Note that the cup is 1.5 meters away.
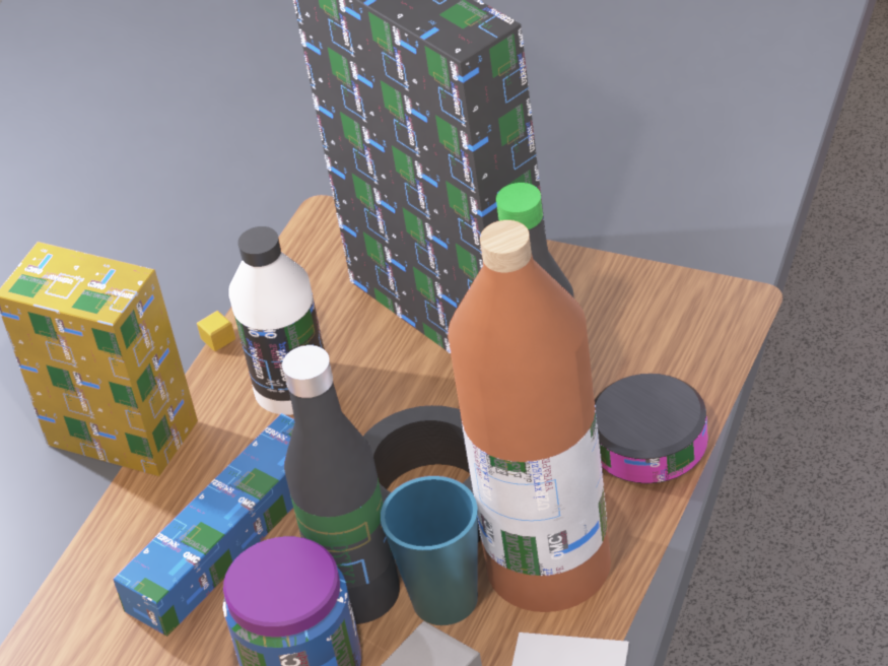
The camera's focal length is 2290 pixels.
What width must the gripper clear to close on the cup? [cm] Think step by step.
Depth ≈ 150.0 cm (from the question)
Edges: (392, 552), (477, 549)
Size in pixels = √((477 − 392)² + (552 − 549)²) = 85 px
Actual size = depth × size in pixels ÷ focal length = 150.0 × 85 ÷ 2290 = 5.6 cm
